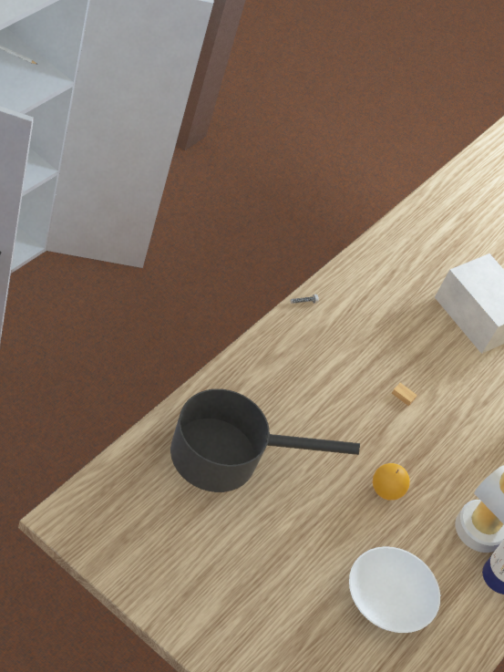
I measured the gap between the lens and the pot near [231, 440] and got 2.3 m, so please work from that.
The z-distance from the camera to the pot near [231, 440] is 2.3 m.
